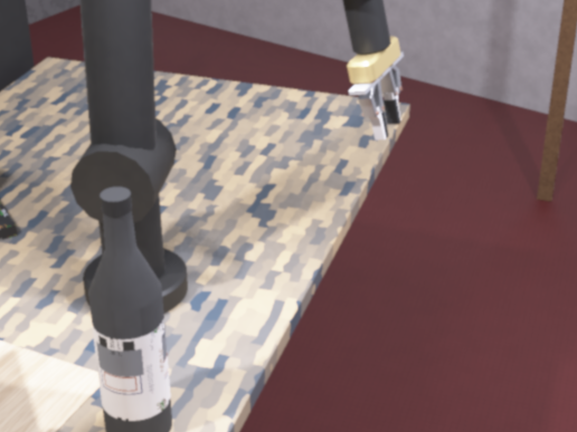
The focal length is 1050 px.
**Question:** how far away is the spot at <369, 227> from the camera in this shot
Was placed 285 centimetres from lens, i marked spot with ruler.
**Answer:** 285 centimetres.

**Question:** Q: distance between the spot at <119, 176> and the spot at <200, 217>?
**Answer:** ~29 centimetres.

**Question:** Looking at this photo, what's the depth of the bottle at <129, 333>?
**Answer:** ~93 centimetres.

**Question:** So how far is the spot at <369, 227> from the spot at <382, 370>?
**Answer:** ~61 centimetres.

